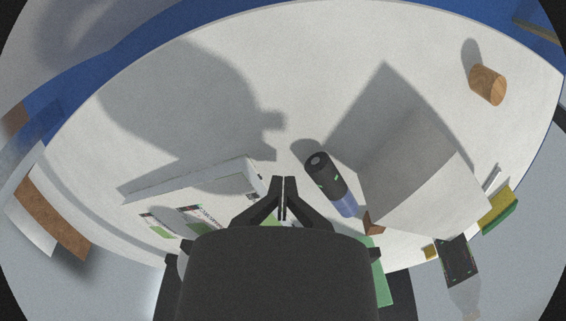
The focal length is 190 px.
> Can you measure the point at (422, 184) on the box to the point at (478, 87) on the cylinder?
8.4cm.
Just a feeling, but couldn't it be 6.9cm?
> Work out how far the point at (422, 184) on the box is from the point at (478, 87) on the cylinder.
8.4cm.
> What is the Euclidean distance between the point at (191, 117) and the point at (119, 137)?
8.7cm.
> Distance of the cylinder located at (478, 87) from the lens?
6.9cm.
